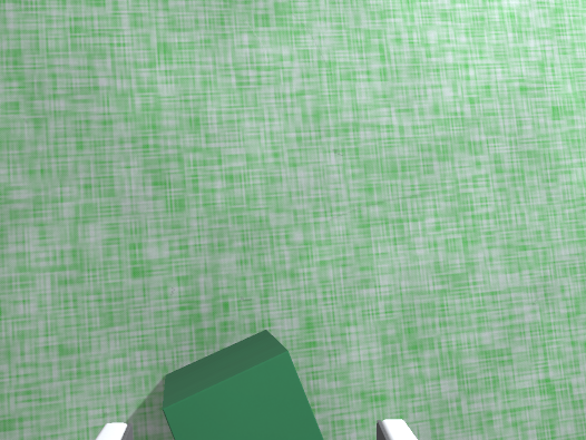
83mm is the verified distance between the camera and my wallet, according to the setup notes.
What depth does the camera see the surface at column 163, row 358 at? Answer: 212mm
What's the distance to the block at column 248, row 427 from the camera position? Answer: 175mm
